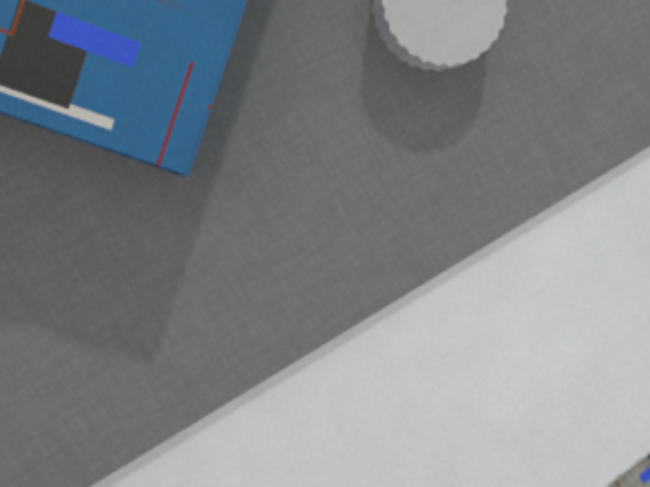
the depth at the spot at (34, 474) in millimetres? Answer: 285 mm
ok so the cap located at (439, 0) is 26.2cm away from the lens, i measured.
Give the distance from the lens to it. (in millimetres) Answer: 262 mm
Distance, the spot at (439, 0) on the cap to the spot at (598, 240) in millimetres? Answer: 83 mm
